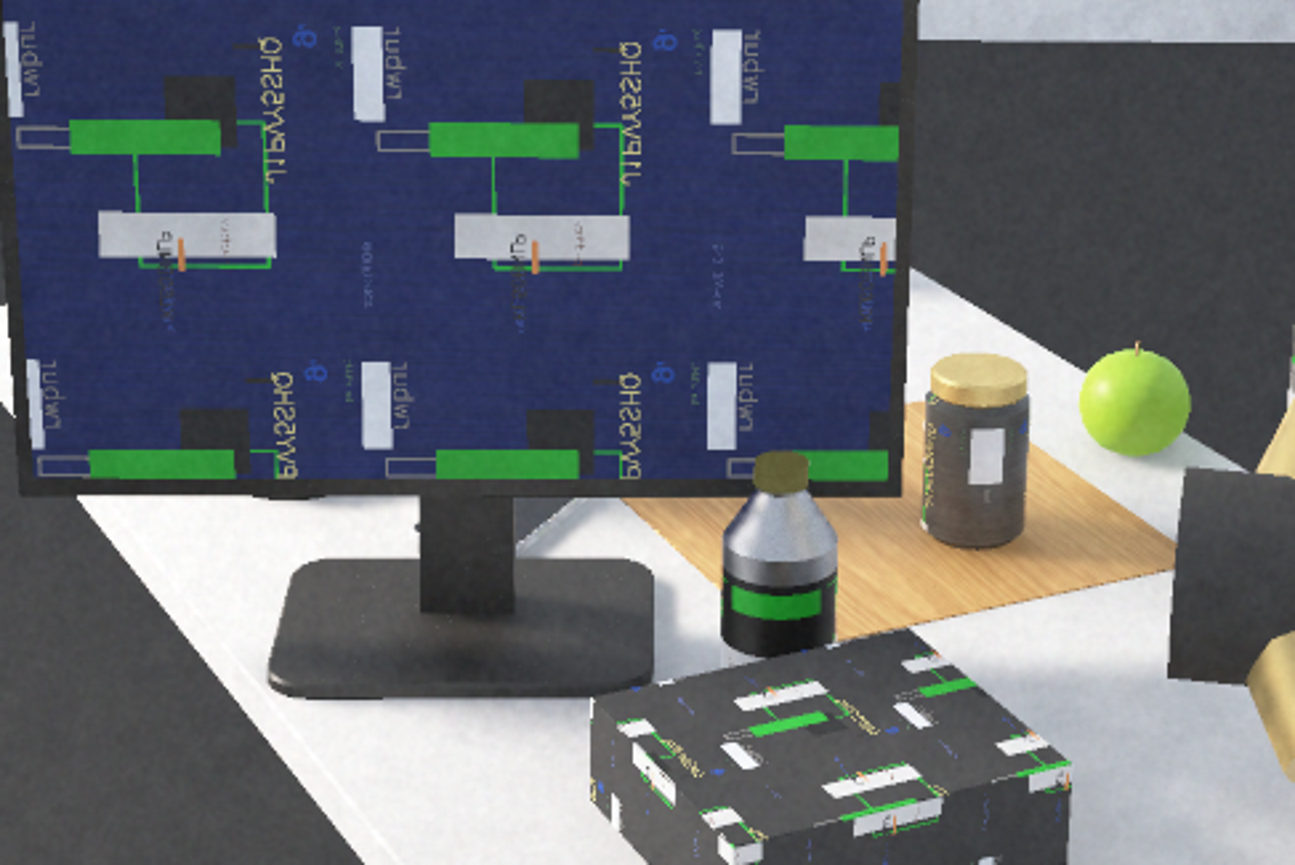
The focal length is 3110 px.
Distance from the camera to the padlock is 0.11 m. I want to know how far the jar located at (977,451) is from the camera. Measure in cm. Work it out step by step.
Physical span ~ 12.3 cm
Edge pixels: (971, 549), (980, 353)
Apparent span = sqrt((980 - 971)**2 + (549 - 353)**2) = 196 px
Depth = focal length * physical span / apparent span = 3110 * 12.3 / 196 = 195.2 cm
